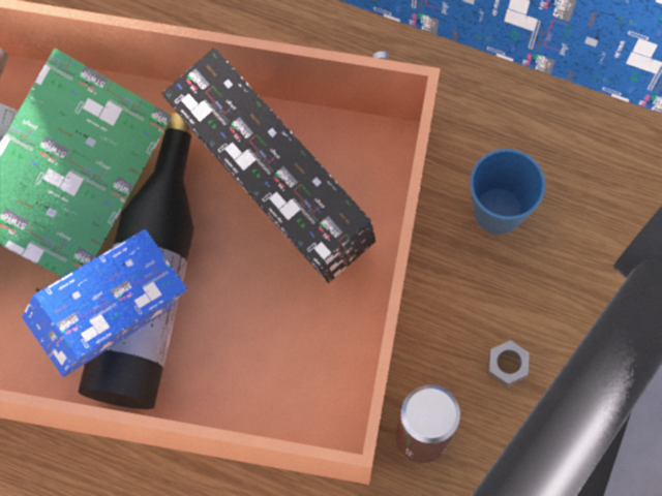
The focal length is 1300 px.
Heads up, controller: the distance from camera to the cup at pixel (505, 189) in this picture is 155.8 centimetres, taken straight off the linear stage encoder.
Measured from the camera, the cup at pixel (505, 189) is 155.8 centimetres away.
